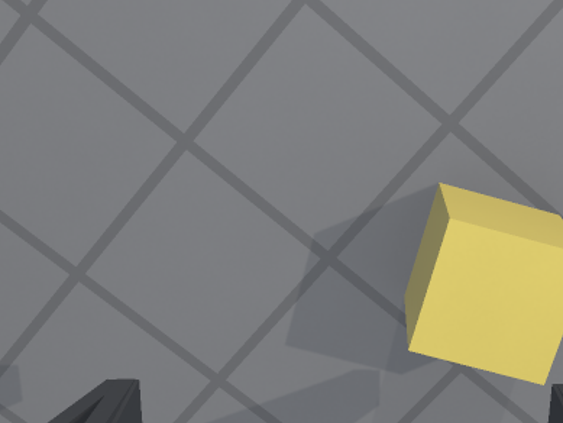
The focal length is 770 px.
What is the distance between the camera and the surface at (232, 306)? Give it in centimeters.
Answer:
About 16 centimeters
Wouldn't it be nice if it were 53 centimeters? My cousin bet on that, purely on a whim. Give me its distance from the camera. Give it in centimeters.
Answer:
About 16 centimeters
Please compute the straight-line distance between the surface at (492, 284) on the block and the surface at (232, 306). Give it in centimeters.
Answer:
About 6 centimeters
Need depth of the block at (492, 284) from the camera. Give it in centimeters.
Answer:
About 12 centimeters
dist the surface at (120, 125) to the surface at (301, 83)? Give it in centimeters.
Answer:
About 4 centimeters
